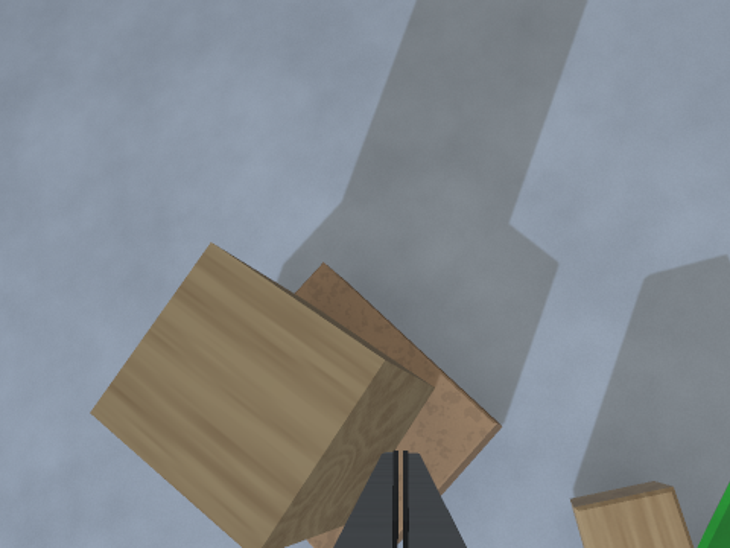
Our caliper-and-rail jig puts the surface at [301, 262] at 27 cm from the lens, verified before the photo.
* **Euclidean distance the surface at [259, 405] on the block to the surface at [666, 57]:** 21.5 cm
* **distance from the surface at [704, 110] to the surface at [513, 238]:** 9.1 cm
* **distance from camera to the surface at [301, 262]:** 27 cm
